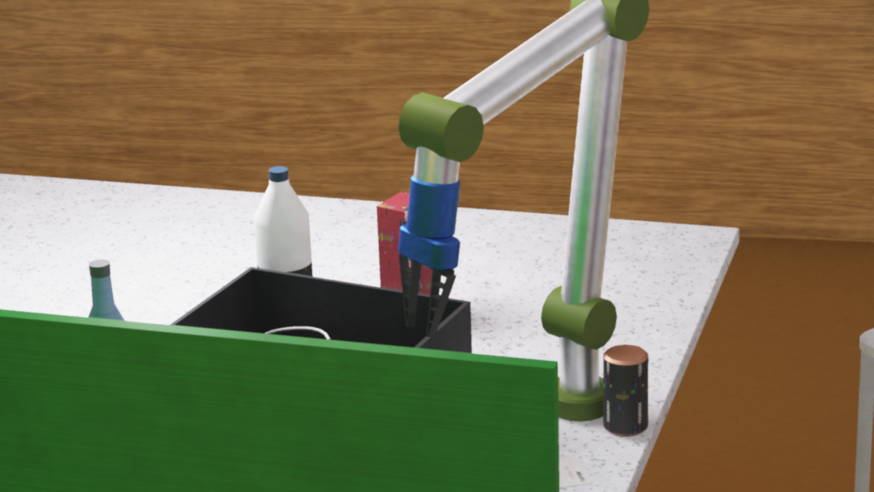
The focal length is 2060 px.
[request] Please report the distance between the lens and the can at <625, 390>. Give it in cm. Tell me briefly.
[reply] It's 299 centimeters away.
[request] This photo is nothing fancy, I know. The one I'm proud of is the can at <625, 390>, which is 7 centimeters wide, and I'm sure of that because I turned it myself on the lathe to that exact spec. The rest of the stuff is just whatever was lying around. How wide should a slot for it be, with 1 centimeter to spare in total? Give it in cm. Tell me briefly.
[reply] That would be 8 centimeters.
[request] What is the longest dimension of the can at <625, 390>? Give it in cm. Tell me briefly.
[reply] It's 14 centimeters long.
